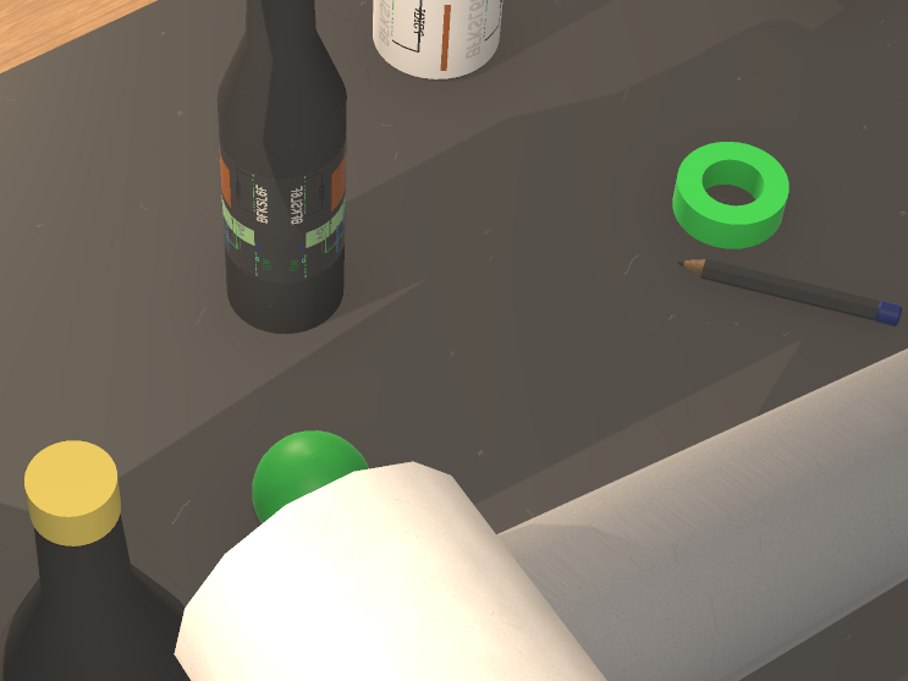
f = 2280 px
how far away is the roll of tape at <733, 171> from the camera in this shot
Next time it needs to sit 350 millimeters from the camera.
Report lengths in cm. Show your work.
Real size ≈ 5.6 cm
Edge pixels: (676, 181), (783, 208)
Size in pixels = √((783 - 676)² + (208 - 181)²) = 110 px
Distance = focal length × real size / size in pixels = 2280 × 5.6 / 110 = 116.1 cm
